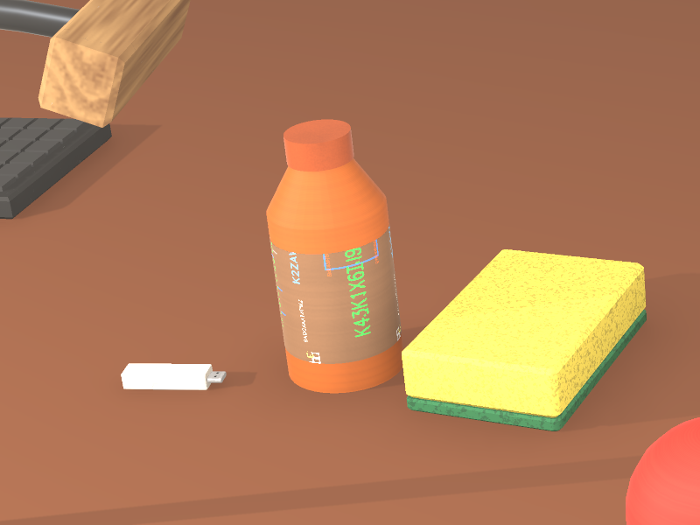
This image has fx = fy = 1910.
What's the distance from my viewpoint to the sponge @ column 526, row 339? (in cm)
roughly 82.5 cm
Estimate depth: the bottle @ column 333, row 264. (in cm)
roughly 83.7 cm
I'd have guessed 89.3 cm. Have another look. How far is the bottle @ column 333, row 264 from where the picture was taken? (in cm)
roughly 83.7 cm
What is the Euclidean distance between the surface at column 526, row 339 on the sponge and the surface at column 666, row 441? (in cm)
roughly 16.2 cm
